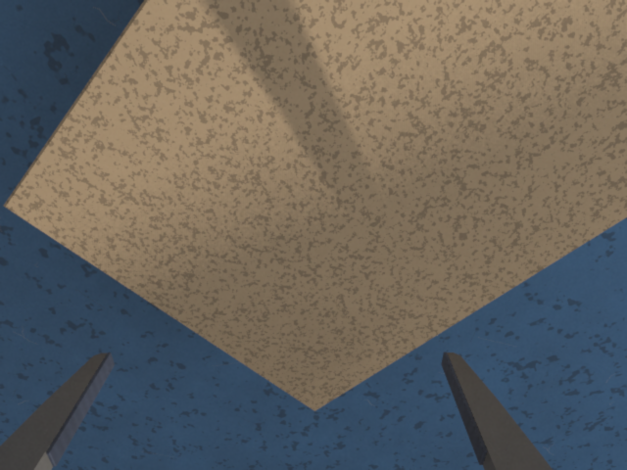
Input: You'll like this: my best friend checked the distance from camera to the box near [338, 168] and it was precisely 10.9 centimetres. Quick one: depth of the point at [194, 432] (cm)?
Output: 26.4 centimetres from the camera.
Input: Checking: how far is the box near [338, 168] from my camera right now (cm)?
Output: That's given as 10.9 centimetres.
